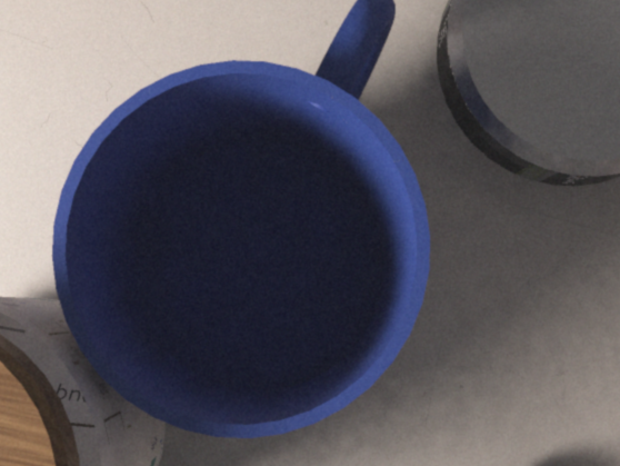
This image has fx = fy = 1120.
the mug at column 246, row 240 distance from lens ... 35.8 cm
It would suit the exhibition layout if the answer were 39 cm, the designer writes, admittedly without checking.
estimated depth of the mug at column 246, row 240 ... 35.8 cm
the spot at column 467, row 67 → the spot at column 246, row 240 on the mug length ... 8.8 cm
